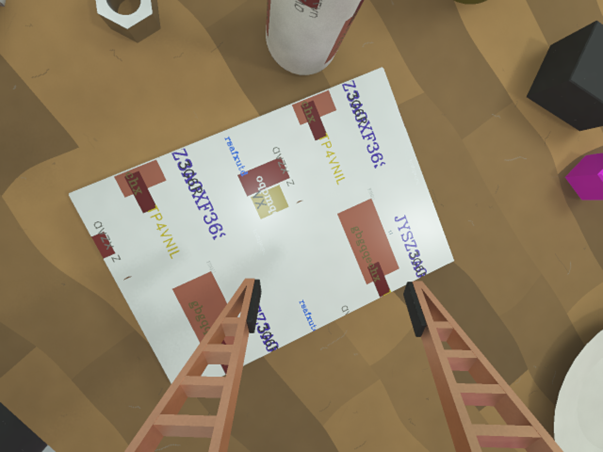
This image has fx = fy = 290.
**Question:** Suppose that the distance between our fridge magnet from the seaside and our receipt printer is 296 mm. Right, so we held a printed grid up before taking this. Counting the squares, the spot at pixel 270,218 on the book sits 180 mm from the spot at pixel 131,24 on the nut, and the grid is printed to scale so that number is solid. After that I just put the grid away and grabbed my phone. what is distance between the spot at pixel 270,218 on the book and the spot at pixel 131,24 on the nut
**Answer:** 180 mm.

